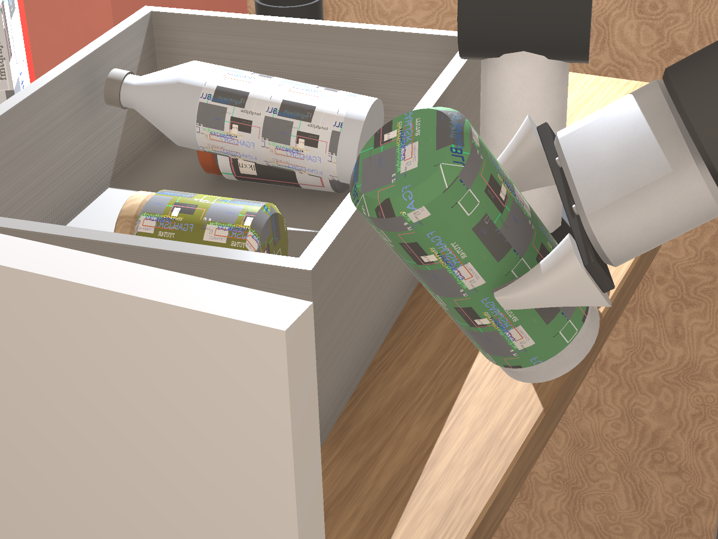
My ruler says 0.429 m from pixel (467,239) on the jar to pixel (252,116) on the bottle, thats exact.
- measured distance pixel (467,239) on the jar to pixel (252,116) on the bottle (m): 0.429
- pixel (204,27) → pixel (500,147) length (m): 0.335
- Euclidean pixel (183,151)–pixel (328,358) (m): 0.434
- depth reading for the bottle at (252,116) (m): 0.99
